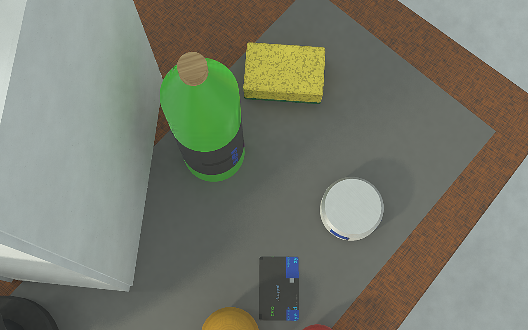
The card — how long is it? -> 85 mm.
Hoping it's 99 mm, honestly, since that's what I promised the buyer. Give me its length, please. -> 85 mm.
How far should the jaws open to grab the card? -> 54 mm.
